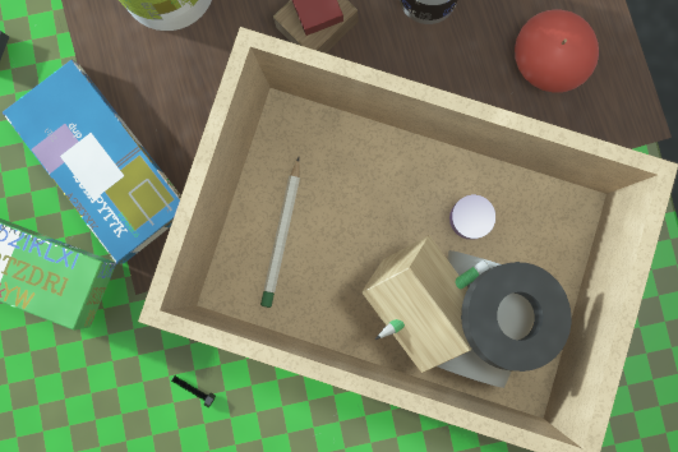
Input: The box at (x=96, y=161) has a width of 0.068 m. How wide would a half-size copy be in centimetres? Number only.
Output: 3.4
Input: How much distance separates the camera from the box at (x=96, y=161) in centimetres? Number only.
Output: 89.7
